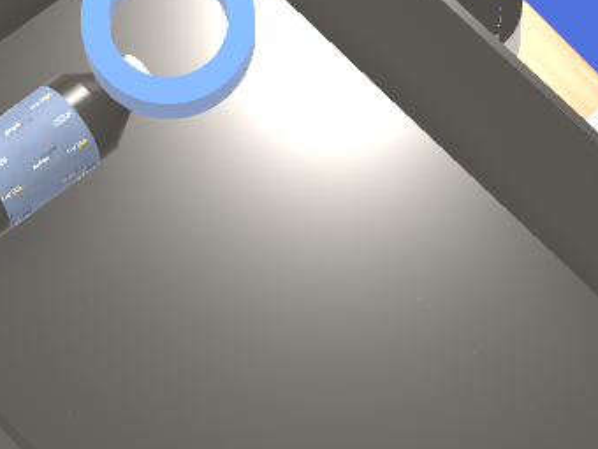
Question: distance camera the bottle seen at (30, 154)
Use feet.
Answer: 9.4 ft

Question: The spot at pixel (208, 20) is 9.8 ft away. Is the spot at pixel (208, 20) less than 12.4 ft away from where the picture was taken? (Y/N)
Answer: Y

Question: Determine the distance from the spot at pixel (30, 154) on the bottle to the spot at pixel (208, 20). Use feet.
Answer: 0.6 ft

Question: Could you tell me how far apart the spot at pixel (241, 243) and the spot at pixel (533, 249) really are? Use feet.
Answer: 0.6 ft

